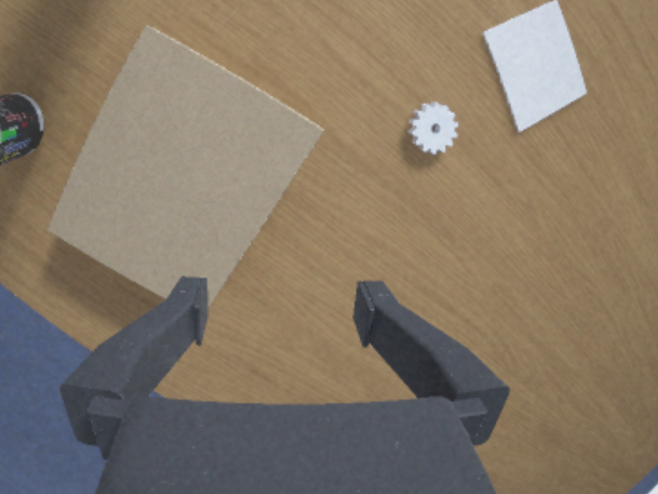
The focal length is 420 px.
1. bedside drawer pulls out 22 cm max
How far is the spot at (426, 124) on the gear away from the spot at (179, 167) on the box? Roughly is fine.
about 19 cm
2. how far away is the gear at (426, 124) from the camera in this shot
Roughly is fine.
about 32 cm
